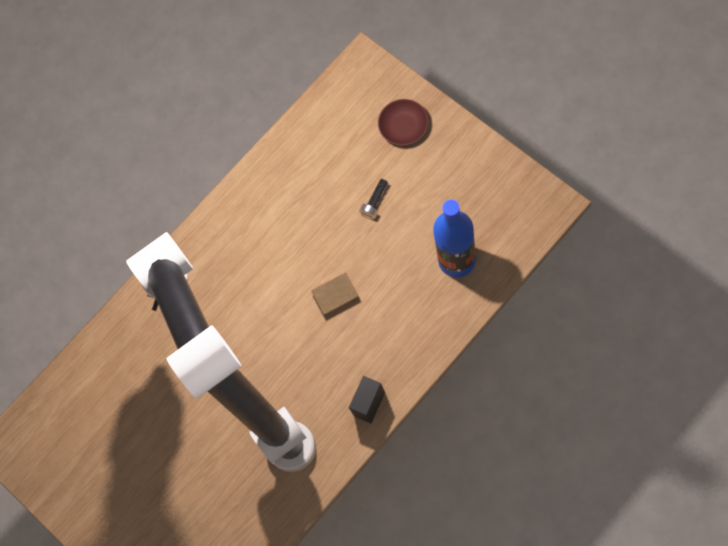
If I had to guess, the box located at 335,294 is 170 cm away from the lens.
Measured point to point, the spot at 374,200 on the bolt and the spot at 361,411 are 45 cm apart.
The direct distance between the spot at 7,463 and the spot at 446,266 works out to 97 cm.
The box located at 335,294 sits 233 cm from the camera.
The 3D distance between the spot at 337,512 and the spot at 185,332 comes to 147 cm.
